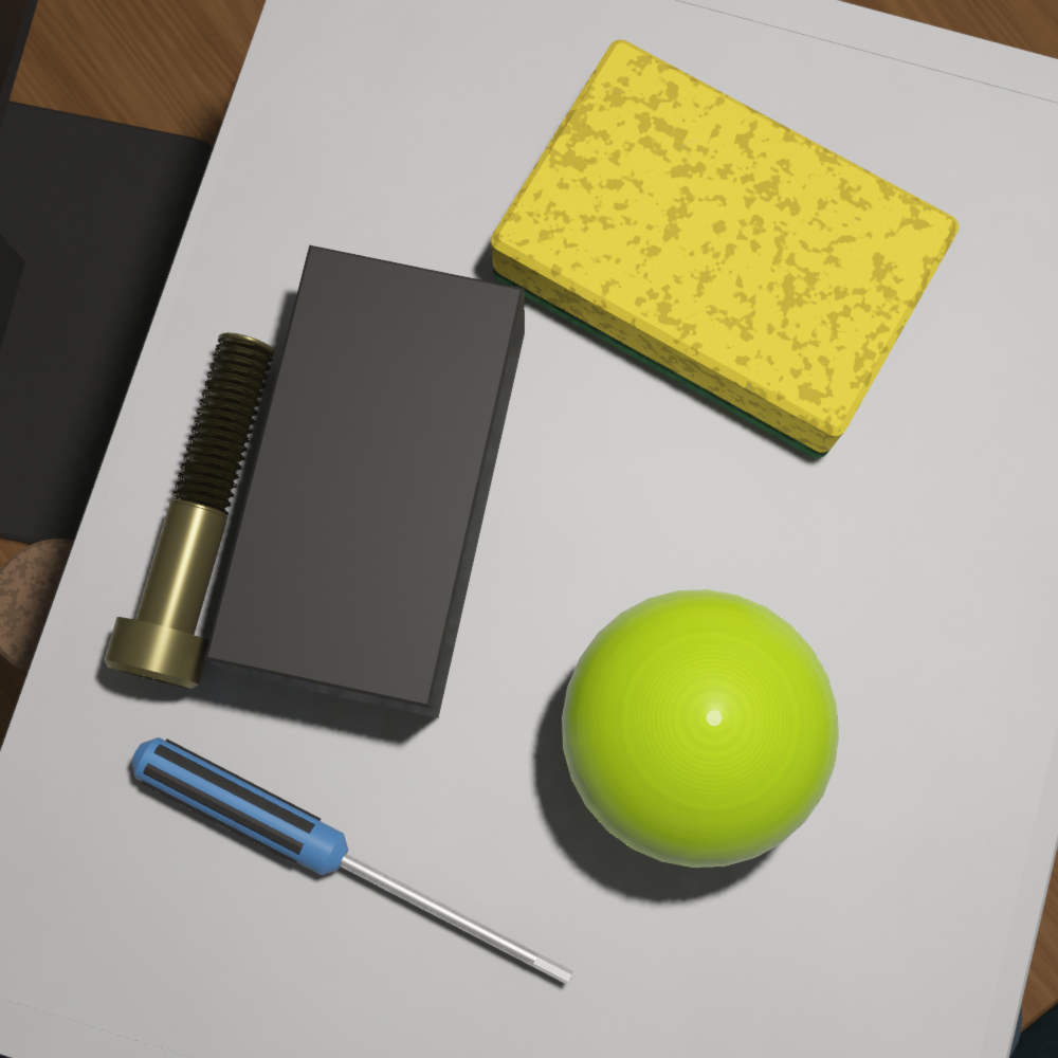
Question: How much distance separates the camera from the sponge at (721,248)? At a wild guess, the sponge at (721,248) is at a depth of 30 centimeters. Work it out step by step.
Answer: True size ≈ 10.4 cm
Endpoints: (545, 148), (894, 343)
Apparent size = √((894 − 545)² + (343 − 148)²) = 400 px
Focal length ≈ 1580 px
Distance from the camera = focal length × true size ÷ apparent size = 1580 × 10.4 ÷ 400 = 41.1 cm
